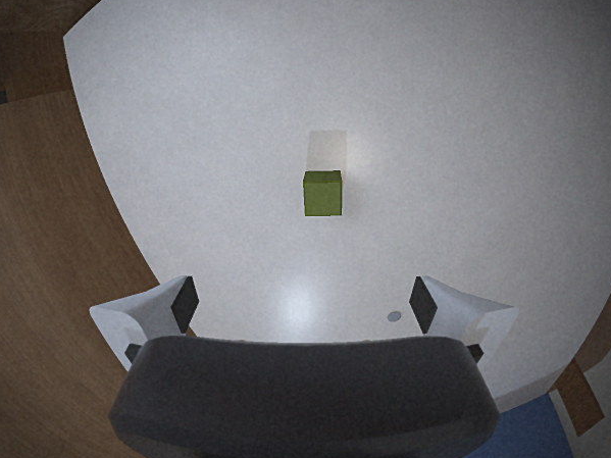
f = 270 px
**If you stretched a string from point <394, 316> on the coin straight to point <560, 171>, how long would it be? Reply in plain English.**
The 3D distance between point <394, 316> on the coin and point <560, 171> comes to 0.291 metres.

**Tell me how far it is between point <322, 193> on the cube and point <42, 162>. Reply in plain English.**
As the crow flies, point <322, 193> on the cube to point <42, 162> is 0.496 metres.

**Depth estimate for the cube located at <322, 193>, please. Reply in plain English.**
The cube located at <322, 193> is at a depth of 0.221 metres.

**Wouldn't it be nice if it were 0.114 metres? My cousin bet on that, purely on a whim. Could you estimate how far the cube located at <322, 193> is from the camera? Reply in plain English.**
The cube located at <322, 193> has a depth from the camera of 0.221 metres.

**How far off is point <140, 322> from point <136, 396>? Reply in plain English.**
Taking depth into account, point <136, 396> and point <140, 322> are 0.036 metres apart.

